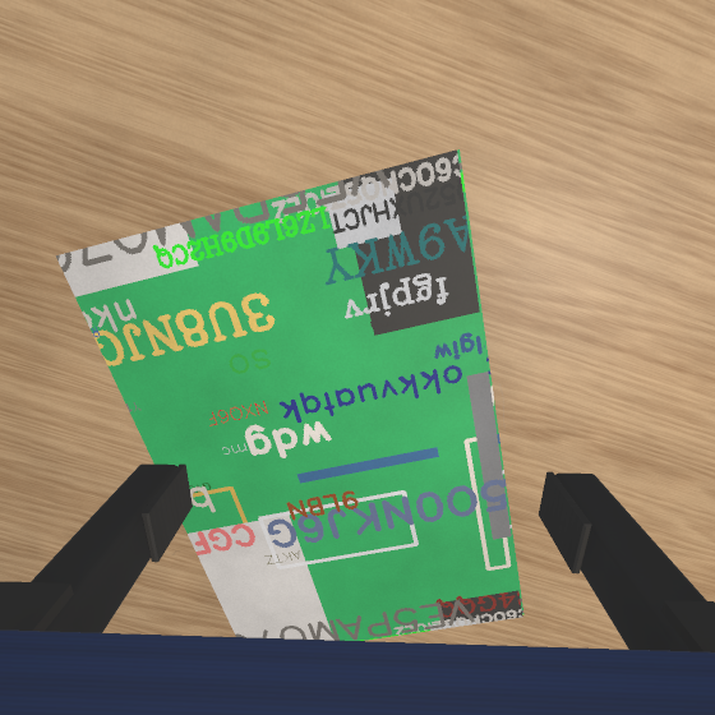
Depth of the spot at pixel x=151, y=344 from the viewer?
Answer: 139 mm
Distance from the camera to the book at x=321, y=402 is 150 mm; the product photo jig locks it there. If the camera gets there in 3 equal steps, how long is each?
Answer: 50 mm
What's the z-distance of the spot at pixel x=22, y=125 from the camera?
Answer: 131 mm
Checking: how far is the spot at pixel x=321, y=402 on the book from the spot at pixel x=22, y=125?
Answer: 138 mm
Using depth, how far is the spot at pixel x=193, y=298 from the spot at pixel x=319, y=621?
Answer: 161 mm
